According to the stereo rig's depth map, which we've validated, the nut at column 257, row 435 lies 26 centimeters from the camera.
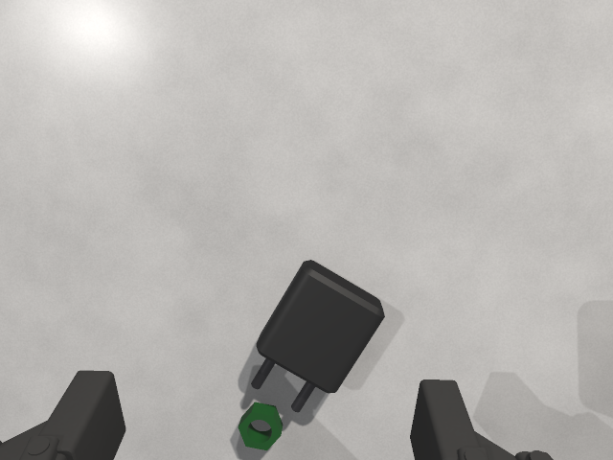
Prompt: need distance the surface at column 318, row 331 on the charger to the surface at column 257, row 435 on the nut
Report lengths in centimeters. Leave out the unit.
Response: 8

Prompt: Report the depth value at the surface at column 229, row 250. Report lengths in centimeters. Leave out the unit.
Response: 25

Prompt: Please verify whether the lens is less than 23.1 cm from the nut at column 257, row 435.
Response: no

